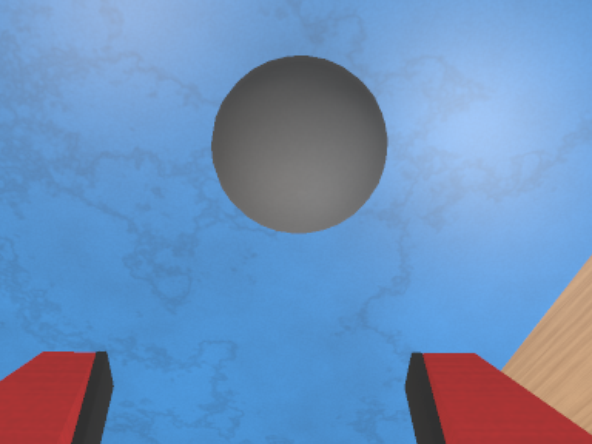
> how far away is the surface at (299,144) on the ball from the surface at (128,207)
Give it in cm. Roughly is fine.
The Euclidean distance from the surface at (299,144) on the ball to the surface at (128,207) measures 7 centimetres.
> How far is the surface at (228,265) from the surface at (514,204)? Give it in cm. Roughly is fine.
Measured point to point, the surface at (228,265) and the surface at (514,204) are 8 centimetres apart.
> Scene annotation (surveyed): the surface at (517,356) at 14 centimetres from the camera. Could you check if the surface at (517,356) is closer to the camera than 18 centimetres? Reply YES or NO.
YES
